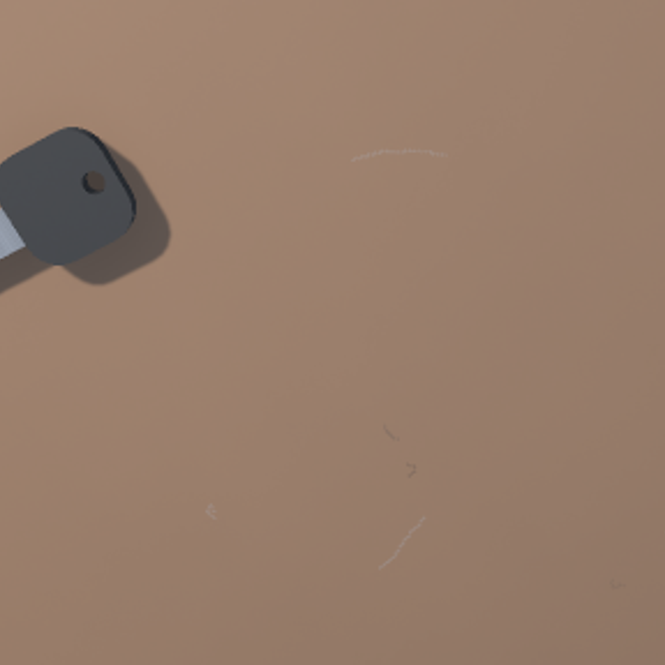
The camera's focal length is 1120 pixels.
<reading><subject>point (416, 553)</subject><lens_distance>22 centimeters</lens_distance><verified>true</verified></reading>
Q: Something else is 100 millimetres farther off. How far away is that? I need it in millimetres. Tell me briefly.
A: Going by the figure you gave, it's 320 millimetres.
